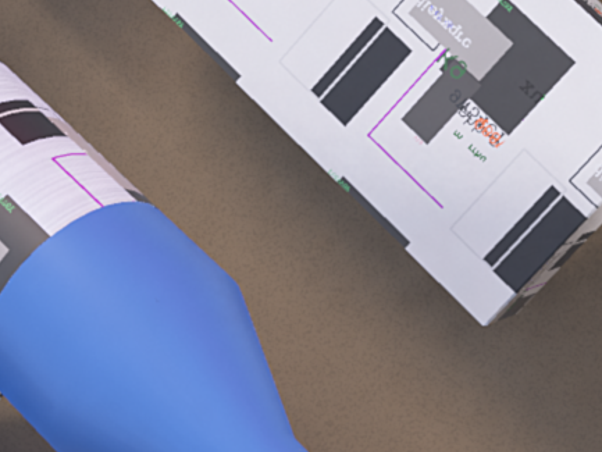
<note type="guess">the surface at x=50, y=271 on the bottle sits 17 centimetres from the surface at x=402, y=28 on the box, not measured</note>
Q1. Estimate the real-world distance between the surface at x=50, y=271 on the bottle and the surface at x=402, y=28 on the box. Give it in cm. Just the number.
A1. 15

